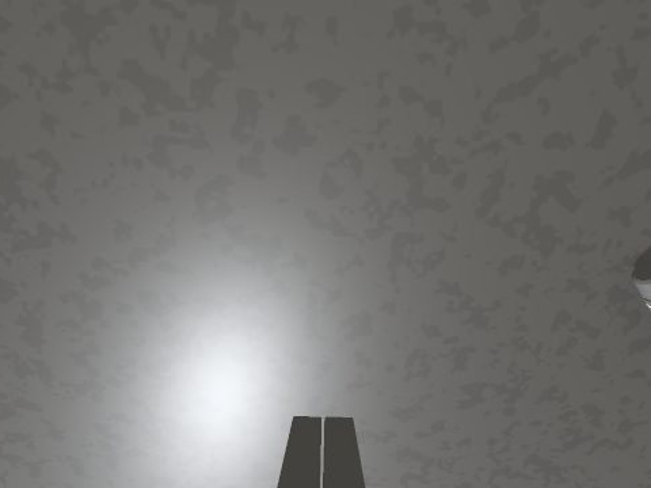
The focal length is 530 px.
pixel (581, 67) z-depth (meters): 0.148
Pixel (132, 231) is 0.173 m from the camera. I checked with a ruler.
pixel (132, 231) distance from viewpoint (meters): 0.173
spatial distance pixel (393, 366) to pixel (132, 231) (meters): 0.107
